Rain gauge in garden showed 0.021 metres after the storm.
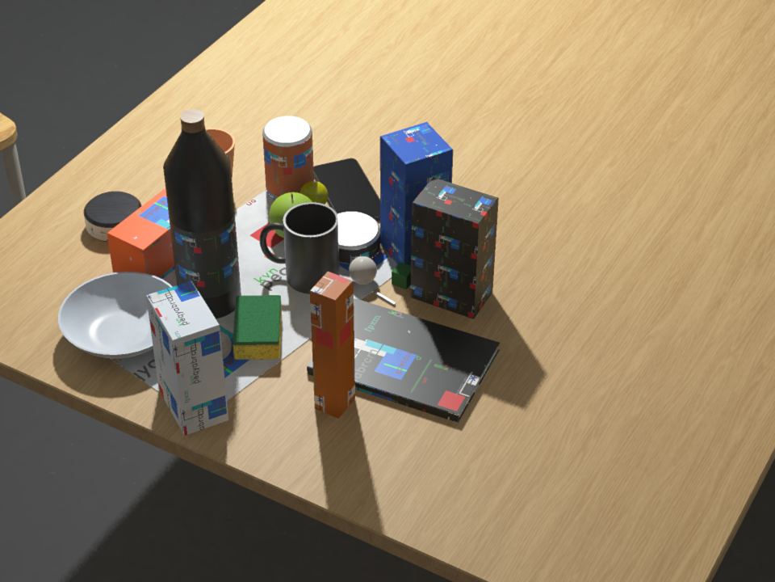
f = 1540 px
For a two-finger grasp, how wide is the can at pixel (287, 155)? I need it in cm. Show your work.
Depth ≈ 228.3 cm
Opposite edges: (264, 158), (313, 155)
Size in pixels = √((313 − 264)² + (158 − 155)²) = 49 px
Real size = depth × size in pixels ÷ focal length = 228.3 × 49 ÷ 1540 = 7.3 cm
